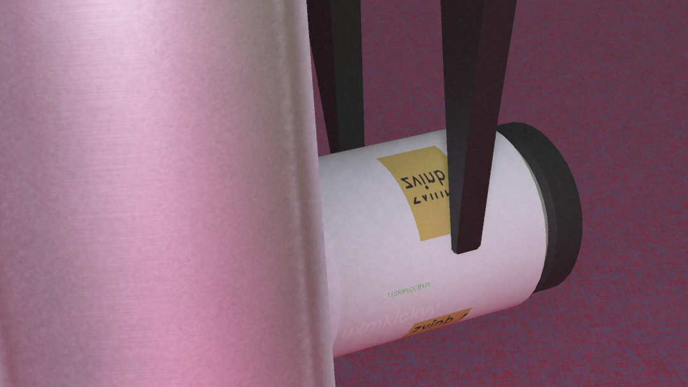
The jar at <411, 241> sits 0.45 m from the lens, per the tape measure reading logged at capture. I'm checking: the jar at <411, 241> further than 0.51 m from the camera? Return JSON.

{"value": false}

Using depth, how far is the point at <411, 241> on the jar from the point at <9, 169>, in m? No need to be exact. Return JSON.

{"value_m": 0.26}

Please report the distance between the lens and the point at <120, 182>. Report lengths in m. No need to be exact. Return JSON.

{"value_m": 0.19}

